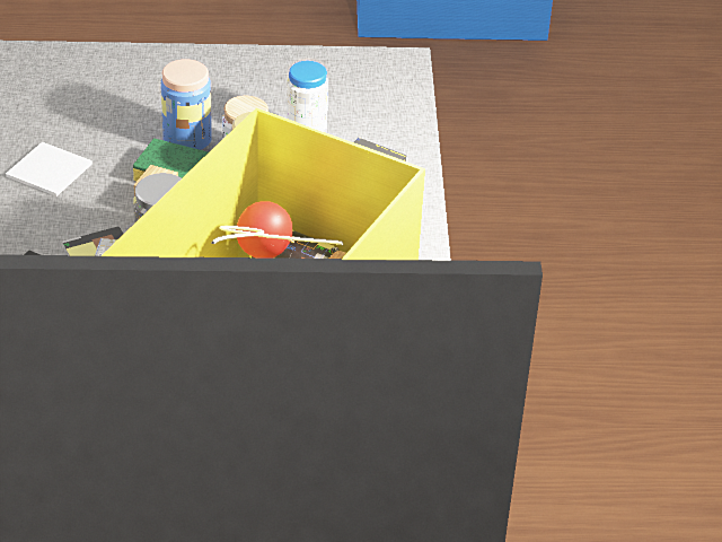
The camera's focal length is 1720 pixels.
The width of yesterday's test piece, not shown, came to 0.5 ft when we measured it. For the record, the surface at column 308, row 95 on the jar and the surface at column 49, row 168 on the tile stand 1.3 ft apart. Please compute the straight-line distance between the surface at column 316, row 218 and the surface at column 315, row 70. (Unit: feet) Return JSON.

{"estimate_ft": 0.9}

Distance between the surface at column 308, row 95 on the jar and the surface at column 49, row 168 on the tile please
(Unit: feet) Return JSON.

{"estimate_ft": 1.3}

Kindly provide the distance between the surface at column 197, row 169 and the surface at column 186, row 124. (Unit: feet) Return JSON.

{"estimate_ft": 1.1}

